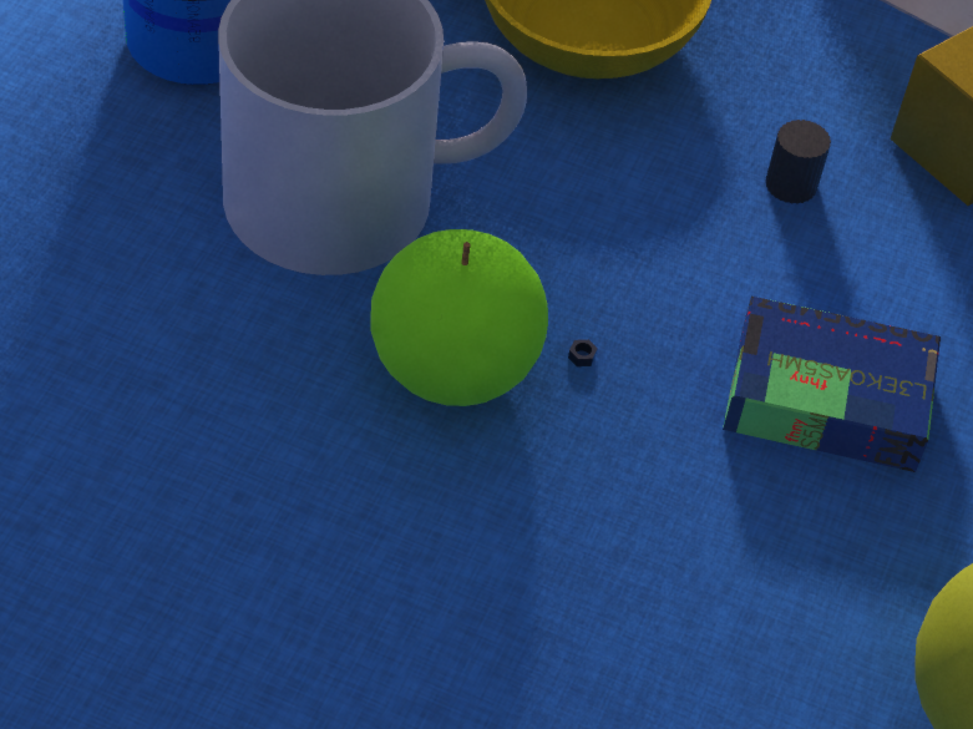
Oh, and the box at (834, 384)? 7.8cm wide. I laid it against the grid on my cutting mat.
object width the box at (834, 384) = 7.8cm
